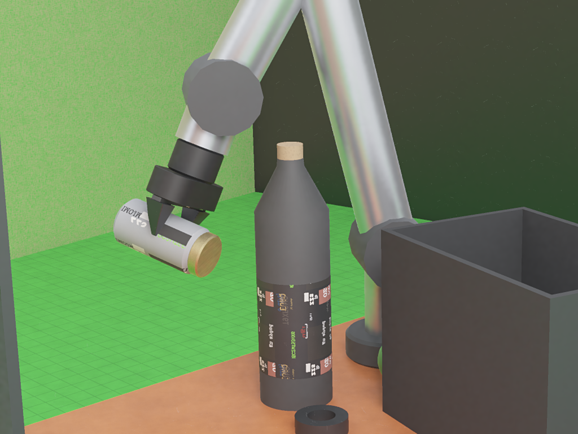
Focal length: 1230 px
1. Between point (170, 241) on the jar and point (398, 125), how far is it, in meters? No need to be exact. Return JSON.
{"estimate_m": 3.4}
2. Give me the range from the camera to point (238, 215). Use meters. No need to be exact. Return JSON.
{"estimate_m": 5}
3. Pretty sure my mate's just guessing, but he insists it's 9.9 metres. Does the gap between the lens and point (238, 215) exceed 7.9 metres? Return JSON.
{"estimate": false}
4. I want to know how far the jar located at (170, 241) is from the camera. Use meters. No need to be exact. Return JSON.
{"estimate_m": 1.5}
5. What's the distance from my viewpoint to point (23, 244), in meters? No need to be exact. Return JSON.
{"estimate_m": 4.4}
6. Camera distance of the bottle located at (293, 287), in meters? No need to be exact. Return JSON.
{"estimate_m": 1.4}
